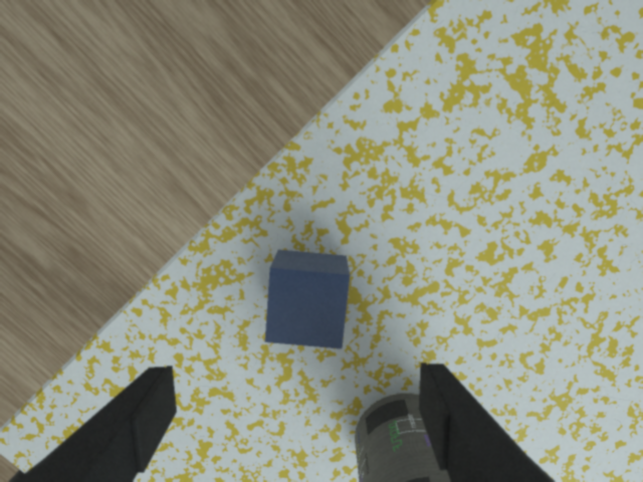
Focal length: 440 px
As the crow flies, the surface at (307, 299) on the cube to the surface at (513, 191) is 11.4cm.
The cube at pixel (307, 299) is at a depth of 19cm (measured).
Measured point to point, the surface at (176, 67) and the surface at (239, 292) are 76.4cm apart.
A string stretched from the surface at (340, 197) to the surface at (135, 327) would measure 12.5cm.
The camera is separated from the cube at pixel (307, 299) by 19cm.
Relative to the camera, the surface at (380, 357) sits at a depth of 23.2cm.
